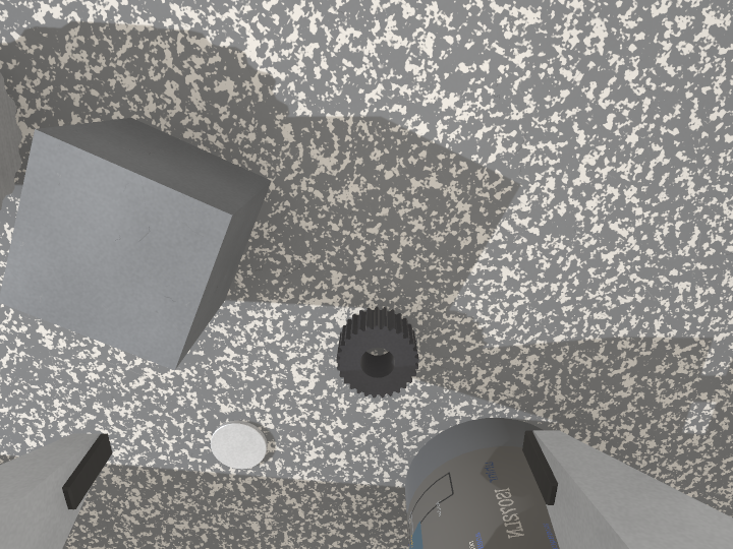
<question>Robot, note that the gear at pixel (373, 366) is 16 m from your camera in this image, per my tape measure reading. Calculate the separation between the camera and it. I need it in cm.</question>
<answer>Roughly 15.9 cm. The 16 m figure must have the wrong number or unit.</answer>
